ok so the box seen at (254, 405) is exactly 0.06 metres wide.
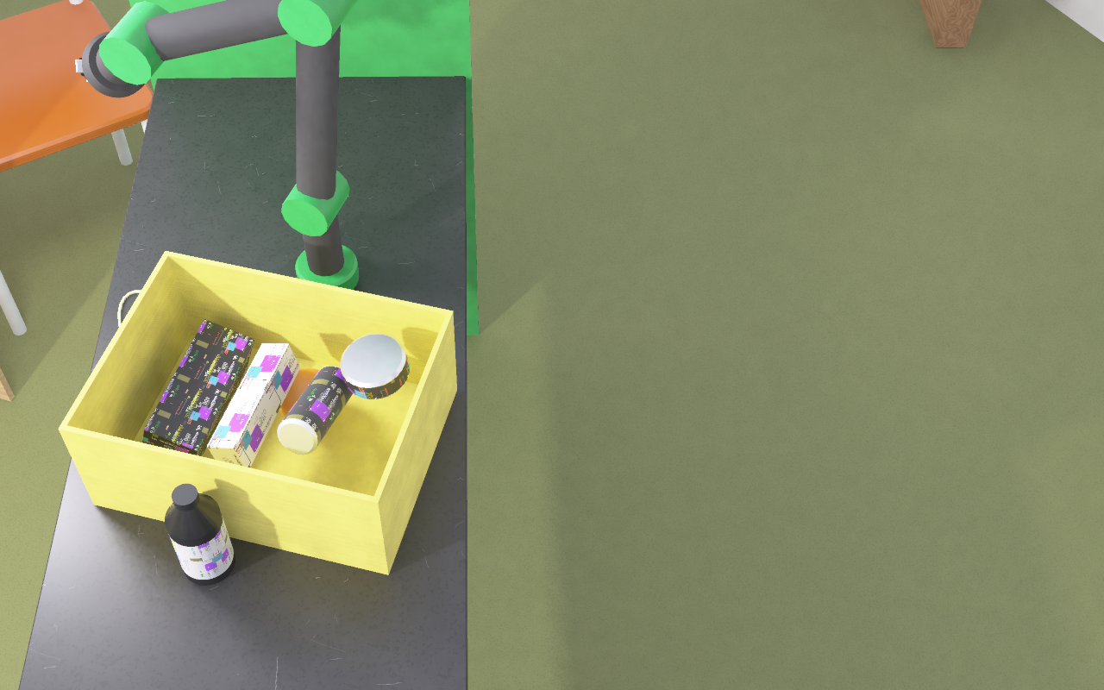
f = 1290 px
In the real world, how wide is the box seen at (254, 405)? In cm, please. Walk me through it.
Actual size ≈ 6.0 cm, as given
So the width is 6.0 cm.
